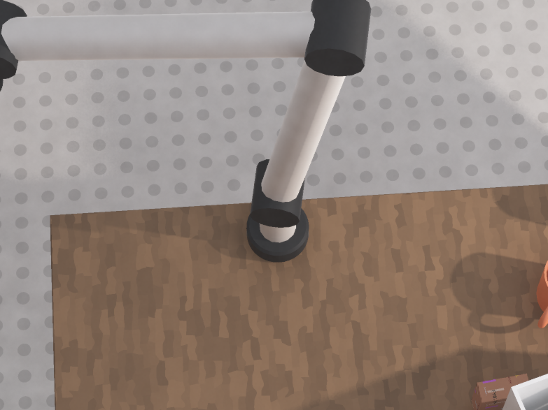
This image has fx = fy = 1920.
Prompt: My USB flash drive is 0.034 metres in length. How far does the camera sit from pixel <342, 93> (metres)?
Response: 3.8

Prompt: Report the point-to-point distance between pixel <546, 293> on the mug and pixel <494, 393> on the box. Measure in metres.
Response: 0.2

